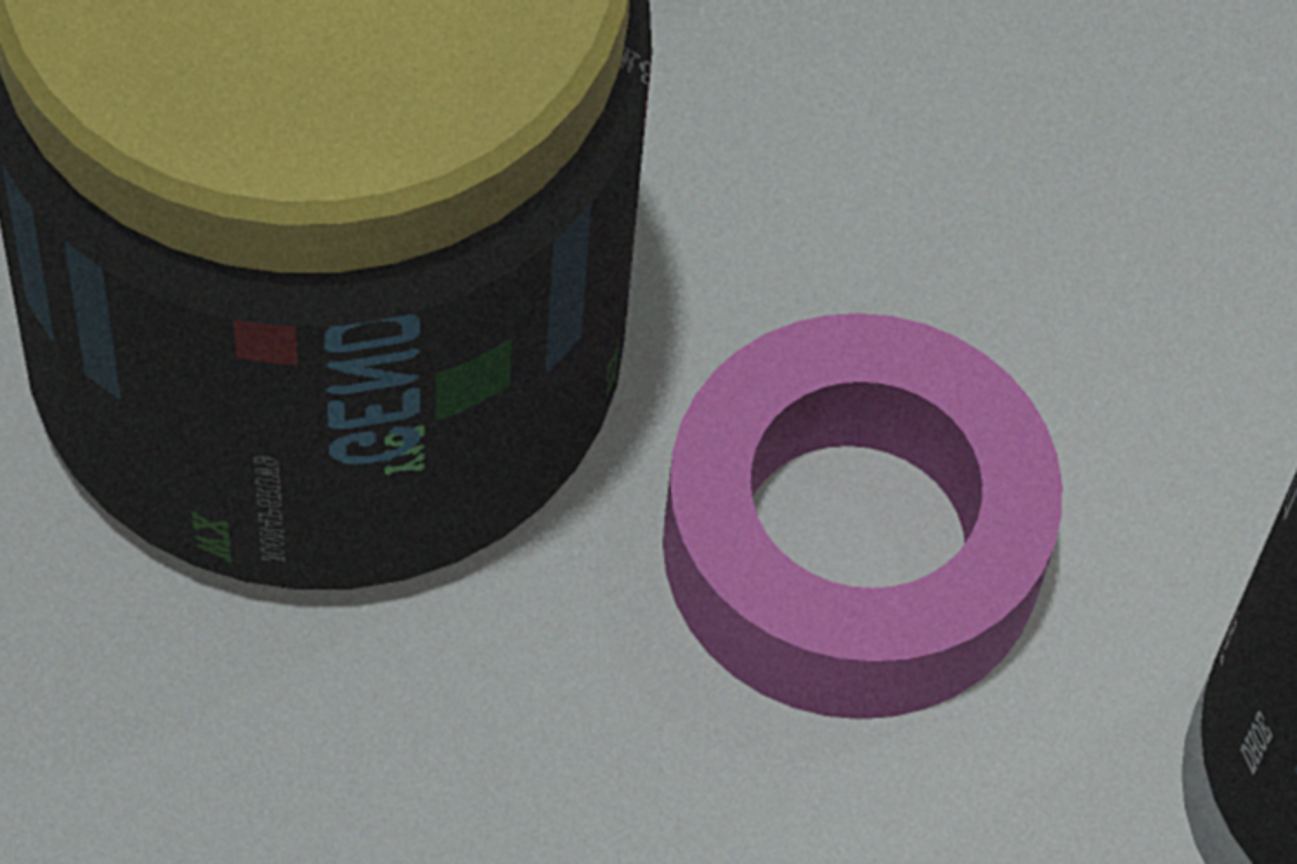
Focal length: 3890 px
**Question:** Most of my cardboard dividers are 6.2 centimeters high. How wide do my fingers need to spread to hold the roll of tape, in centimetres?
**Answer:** 5.3

